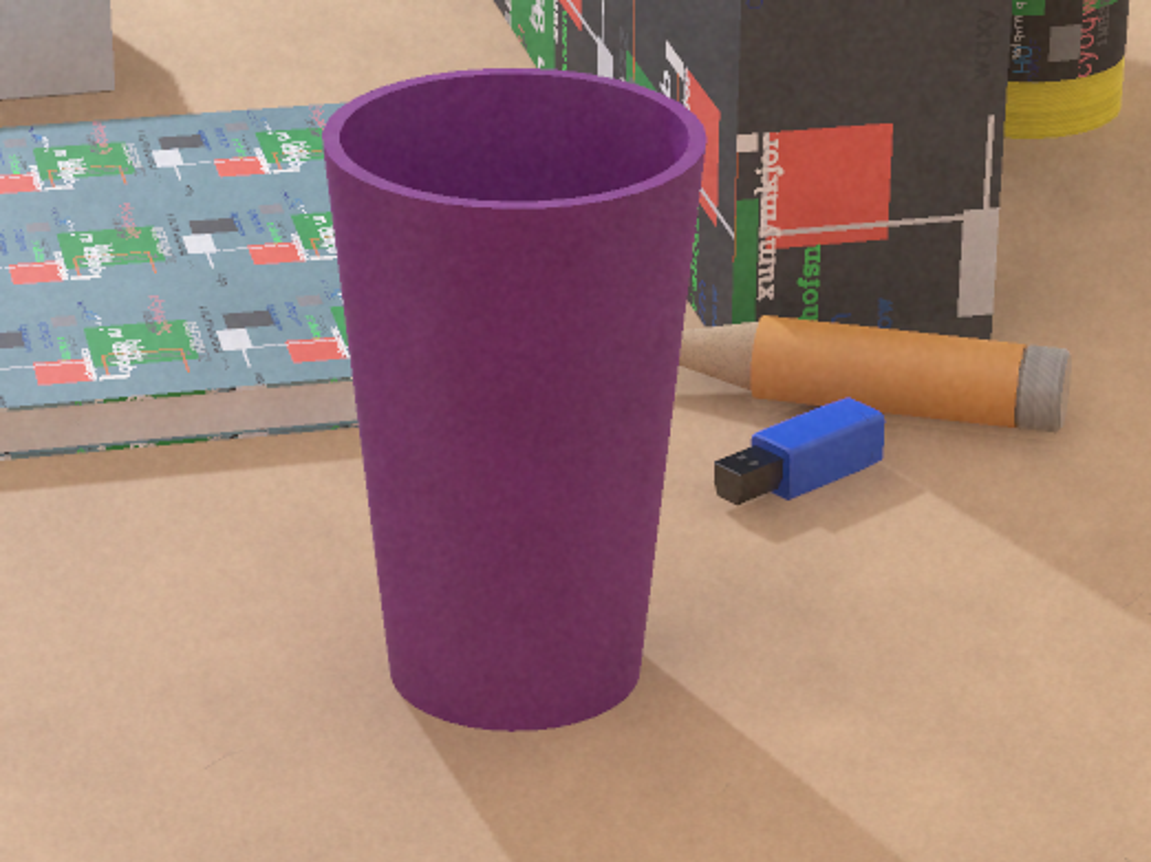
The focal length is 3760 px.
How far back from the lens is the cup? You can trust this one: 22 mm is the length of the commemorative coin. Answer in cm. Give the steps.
True span ≈ 11.7 cm
Opposite edges: (441, 719), (523, 69)
Span in pixels = √((523 - 441)² + (719 - 69)²) = 655 px
Depth = focal length · true span / span in pixels = 3760 · 11.7 / 655 = 67.2 cm
